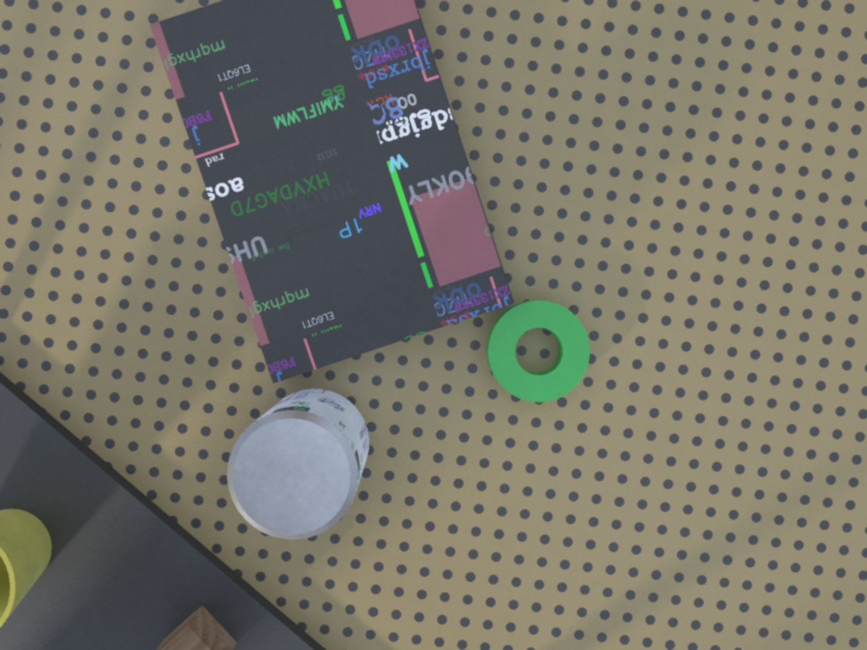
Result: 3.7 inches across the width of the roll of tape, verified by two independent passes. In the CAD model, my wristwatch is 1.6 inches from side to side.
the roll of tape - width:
3.7 inches
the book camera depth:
29.5 inches
